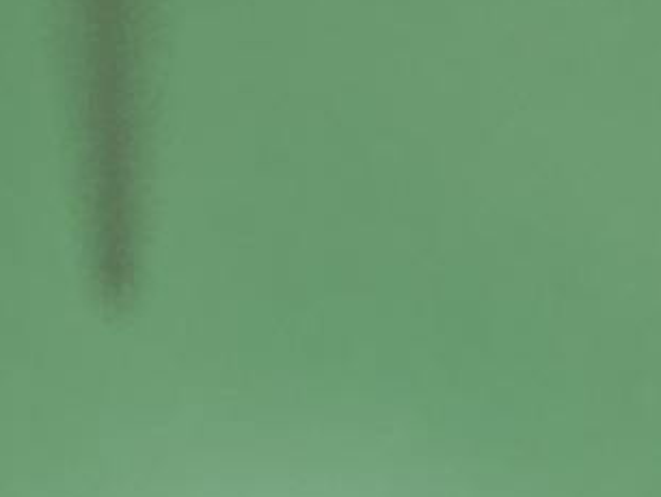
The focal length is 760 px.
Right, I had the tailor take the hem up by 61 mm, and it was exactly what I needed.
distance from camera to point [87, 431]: 139 mm.
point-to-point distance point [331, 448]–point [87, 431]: 46 mm.
